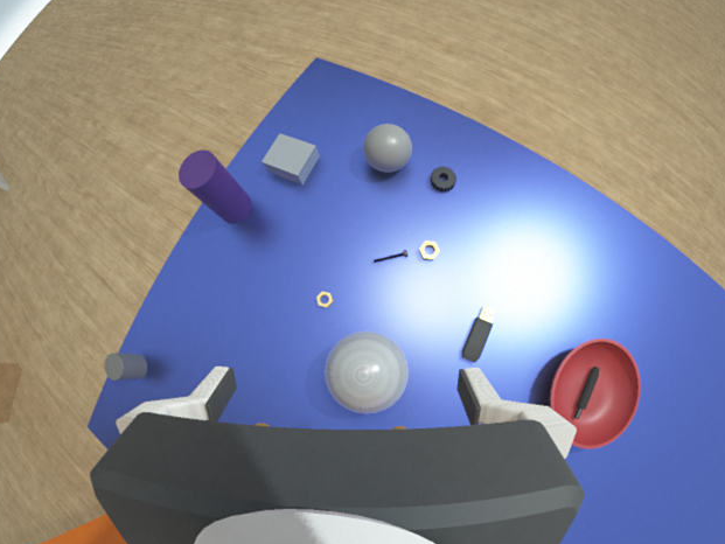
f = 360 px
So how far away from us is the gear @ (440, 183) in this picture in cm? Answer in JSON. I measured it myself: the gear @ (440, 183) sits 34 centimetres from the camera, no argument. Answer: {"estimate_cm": 34}
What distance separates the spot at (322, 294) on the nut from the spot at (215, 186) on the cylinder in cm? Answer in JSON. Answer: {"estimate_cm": 13.6}
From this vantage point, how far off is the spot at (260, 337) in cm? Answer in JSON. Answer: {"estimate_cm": 33.1}
